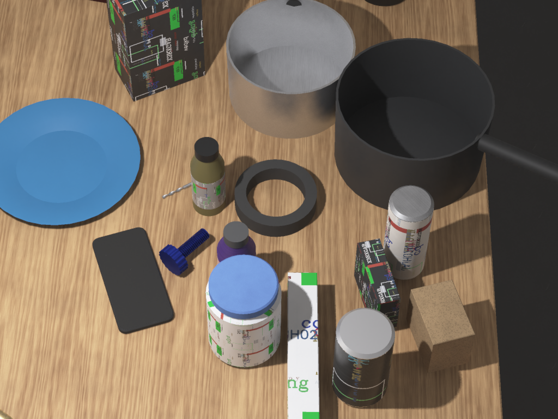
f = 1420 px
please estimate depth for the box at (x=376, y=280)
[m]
1.67 m
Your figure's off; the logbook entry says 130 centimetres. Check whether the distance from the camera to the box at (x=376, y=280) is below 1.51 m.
Yes
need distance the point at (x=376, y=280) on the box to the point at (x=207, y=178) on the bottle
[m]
0.19 m
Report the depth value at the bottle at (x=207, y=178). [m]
1.36 m
